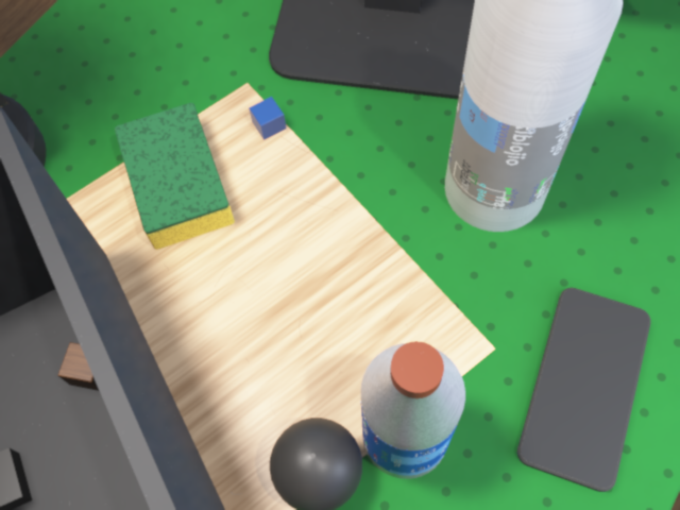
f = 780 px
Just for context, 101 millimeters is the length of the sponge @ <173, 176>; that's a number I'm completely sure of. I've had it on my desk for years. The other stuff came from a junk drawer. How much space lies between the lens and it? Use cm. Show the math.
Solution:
Physical size ~ 10.1 cm (from the question)
Opposite edges: (152, 115), (192, 237)
Size in the image = sqrt((192 - 152)**2 + (237 - 115)**2) = 128 px
Distance = focal length * physical size / size in the image = 780 * 10.1 / 128 = 61.5 cm
